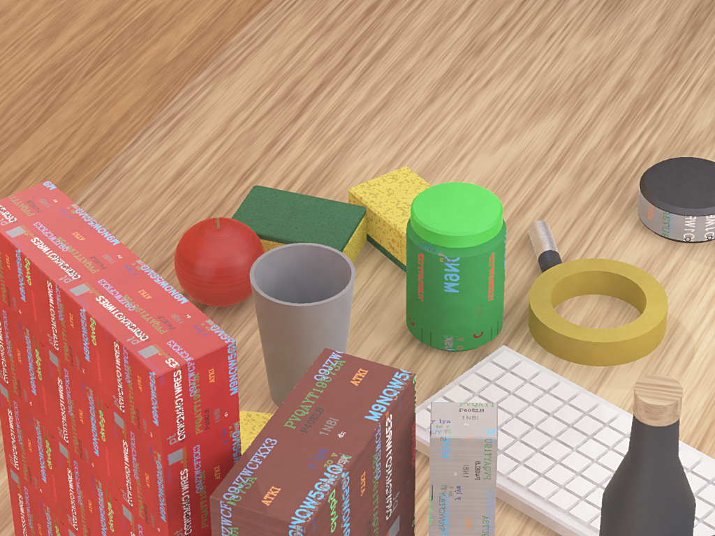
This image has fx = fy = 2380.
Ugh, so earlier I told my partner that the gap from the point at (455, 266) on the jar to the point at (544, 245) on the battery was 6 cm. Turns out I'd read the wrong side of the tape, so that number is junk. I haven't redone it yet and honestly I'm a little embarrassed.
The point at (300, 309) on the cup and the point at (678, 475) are 36 cm apart.
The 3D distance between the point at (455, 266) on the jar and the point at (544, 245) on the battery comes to 16 cm.
